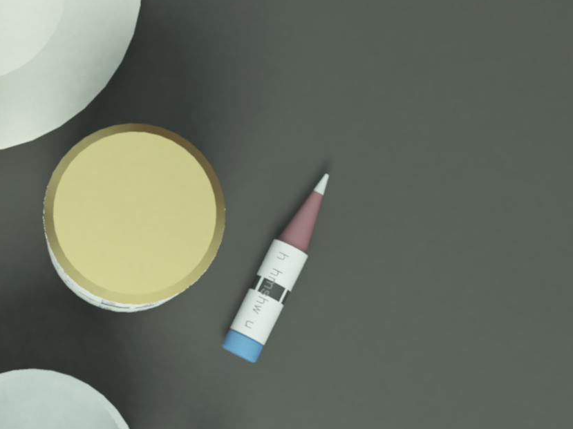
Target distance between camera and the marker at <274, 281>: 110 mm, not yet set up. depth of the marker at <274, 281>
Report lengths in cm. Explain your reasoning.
True span ≈ 1.7 cm
Edges: (265, 256), (298, 273)
Span in pixels = sqrt((298 - 265)^2 + (273 - 256)^2) = 37 px
Focal length ≈ 1810 px
Distance from the camera = focal length * true span / span in pixels = 1810 * 1.7 / 37 = 83.2 cm
